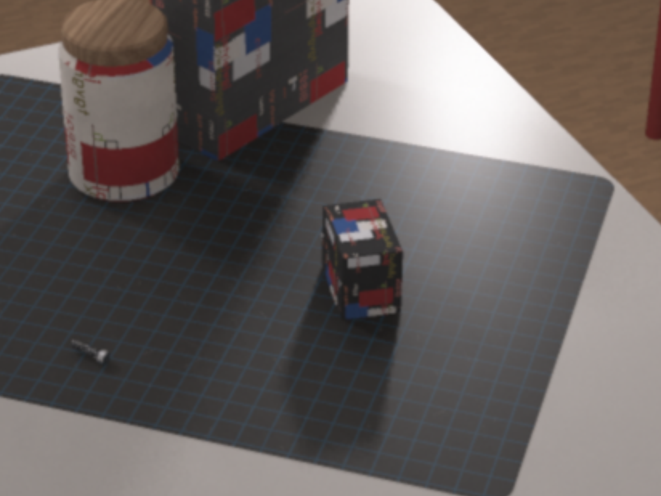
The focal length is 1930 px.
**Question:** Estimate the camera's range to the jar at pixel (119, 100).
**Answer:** I'd say 1.33 meters.

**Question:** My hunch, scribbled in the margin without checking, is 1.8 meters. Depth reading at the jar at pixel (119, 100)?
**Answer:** 1.33 meters from the camera.

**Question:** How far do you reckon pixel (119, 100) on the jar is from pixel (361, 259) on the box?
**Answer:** Approximately 0.21 meters.

